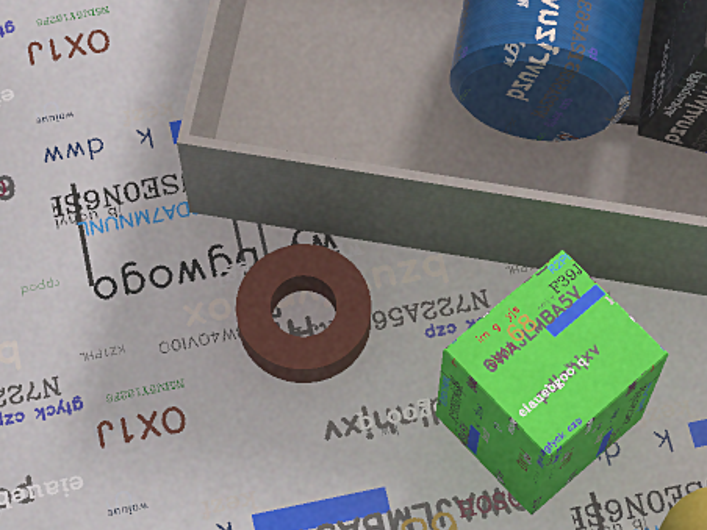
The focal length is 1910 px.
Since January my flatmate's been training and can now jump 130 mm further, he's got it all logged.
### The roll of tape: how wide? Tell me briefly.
It's about 64 mm across.

